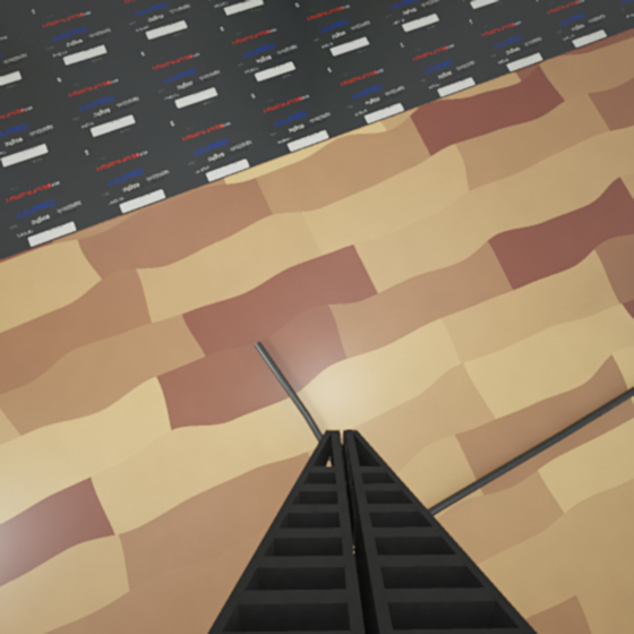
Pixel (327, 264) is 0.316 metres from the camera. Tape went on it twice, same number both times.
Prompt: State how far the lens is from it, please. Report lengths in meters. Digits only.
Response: 0.316

